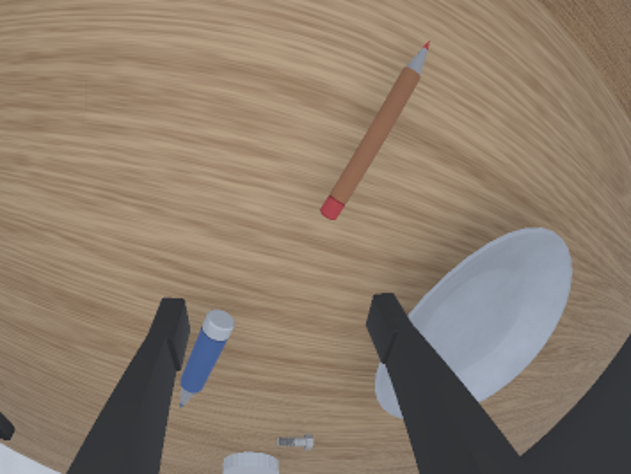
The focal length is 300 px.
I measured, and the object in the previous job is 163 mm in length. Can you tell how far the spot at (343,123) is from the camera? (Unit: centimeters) About 12.4 centimeters.
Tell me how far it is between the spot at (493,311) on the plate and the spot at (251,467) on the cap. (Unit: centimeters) It's about 24.2 centimeters.
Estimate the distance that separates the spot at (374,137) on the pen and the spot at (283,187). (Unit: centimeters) approx 4.5 centimeters
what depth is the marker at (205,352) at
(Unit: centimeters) It's 14.5 centimeters away.
